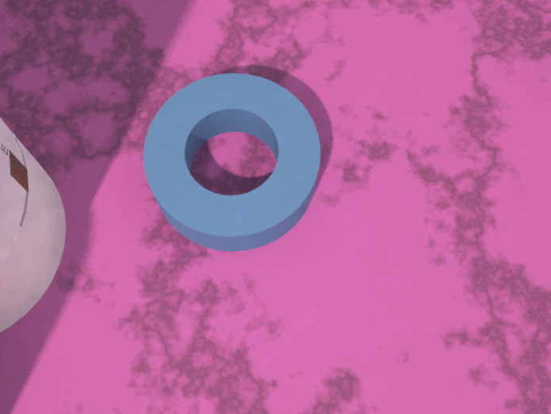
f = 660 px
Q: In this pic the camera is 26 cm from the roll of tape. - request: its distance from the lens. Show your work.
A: Distance from the camera = 26.0 cm (given)
Answer: 26.0 cm
